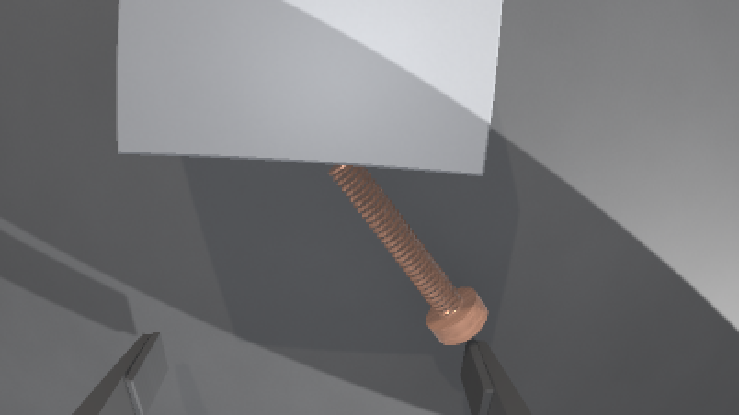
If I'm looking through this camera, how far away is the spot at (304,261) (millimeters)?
about 122 millimeters
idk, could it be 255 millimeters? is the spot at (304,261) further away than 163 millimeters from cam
no
